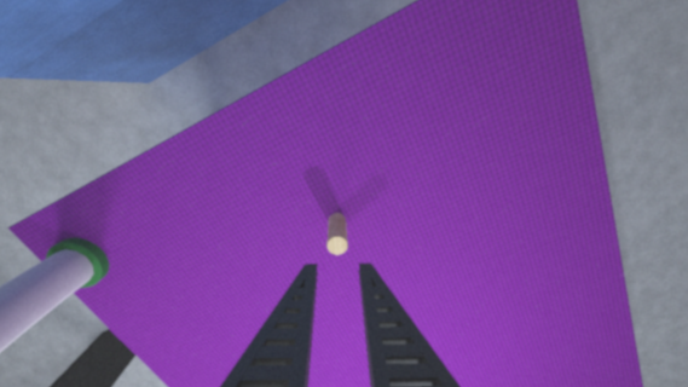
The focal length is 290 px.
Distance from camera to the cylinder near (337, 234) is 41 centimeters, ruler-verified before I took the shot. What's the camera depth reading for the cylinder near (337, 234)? 41 centimeters
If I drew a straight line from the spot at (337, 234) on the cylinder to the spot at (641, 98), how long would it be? ~140.7 centimeters
